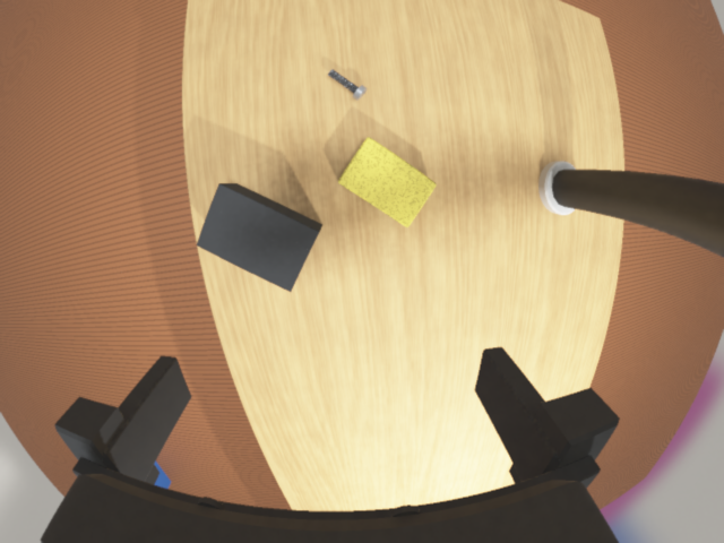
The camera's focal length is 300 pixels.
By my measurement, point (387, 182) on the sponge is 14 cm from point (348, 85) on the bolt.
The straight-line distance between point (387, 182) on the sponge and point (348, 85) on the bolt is 14 cm.
